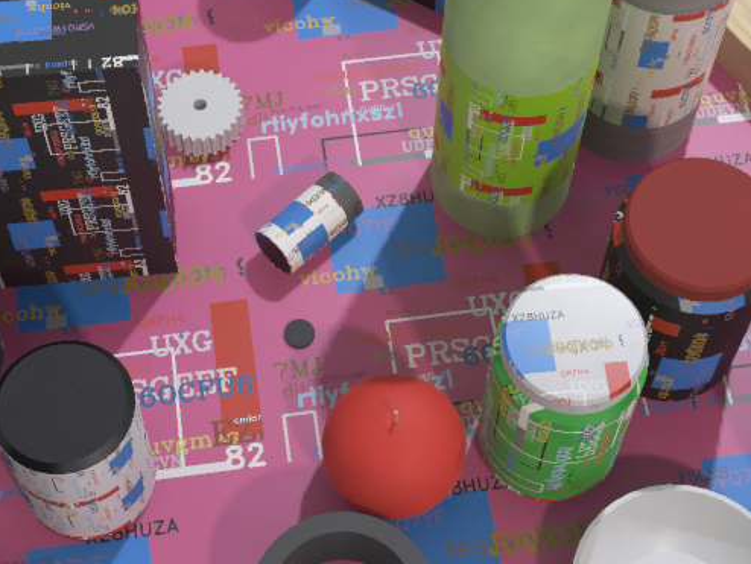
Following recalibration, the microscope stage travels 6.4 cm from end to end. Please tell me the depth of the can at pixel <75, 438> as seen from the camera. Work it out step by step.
Real span ≈ 7.1 cm
Edges: (6, 460), (142, 421)
Span in the image = √((142 − 6)² + (460 − 421)²) = 141 px
Focal length ≈ 1630 px
Depth = focal length × real span / span in the image = 1630 × 7.1 / 141 = 82.1 cm
